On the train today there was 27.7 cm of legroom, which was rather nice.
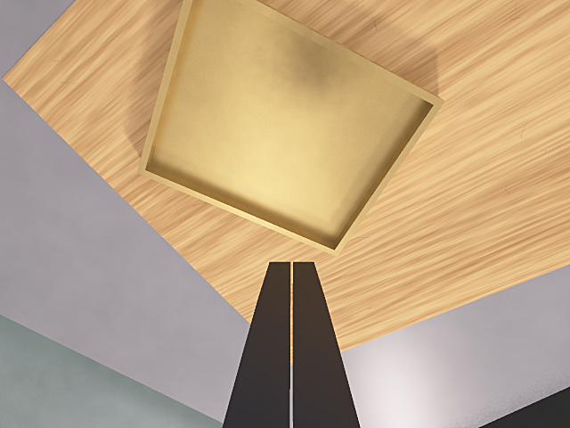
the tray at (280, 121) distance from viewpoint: 22.1 cm
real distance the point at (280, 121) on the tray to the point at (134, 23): 9.6 cm
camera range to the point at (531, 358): 32 cm
